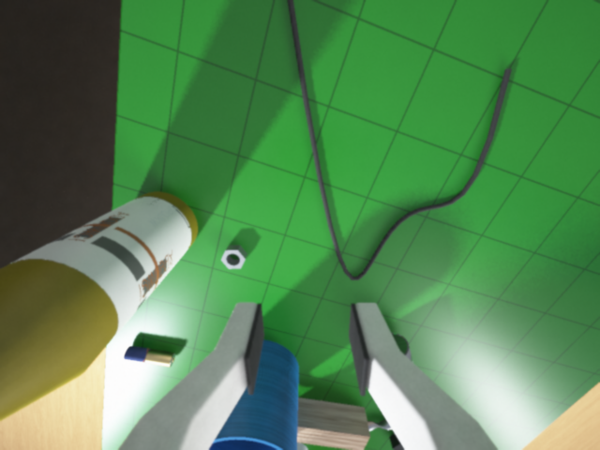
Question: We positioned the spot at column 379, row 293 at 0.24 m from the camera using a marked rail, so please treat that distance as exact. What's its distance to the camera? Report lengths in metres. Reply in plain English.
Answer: No need to estimate: it's 0.24 m.

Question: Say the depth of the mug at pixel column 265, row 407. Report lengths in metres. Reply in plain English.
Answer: Depth: 0.207 m.

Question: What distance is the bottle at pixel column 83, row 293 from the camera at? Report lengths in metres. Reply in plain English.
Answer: Depth: 0.109 m.

